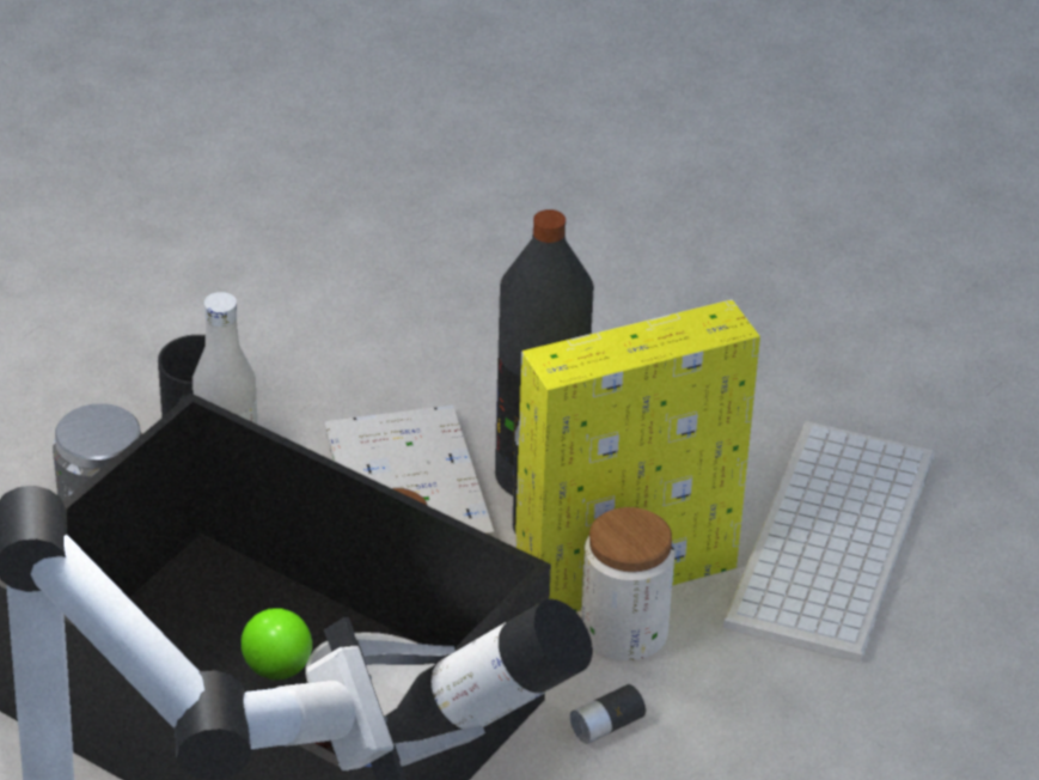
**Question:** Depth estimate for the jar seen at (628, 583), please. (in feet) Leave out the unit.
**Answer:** 8.7

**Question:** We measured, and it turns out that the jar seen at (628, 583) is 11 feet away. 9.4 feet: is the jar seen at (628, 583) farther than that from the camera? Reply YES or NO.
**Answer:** YES

